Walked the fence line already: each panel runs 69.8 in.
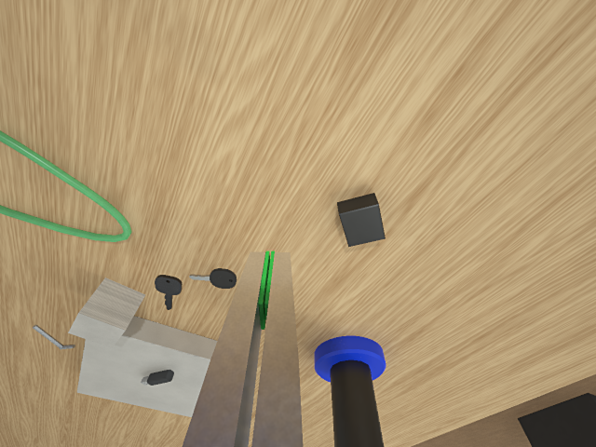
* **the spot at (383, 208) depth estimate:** 9.1 in
